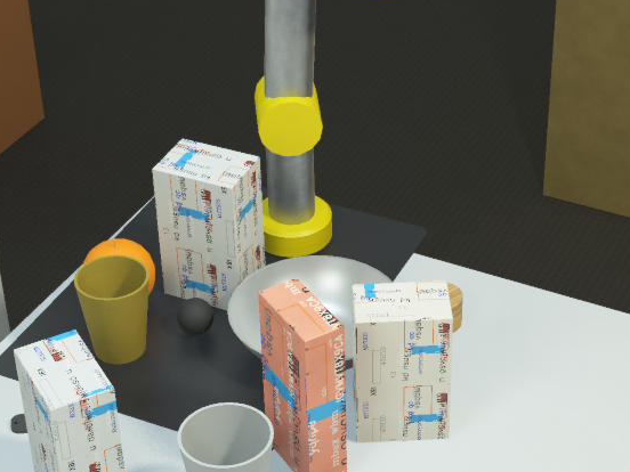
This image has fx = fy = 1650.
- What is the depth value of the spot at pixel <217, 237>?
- 1.7 m
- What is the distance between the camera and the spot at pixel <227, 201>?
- 1.7 m
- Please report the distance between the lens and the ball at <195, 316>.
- 1.7 m
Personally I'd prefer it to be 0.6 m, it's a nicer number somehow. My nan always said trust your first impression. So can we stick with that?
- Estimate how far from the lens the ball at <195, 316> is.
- 1.7 m
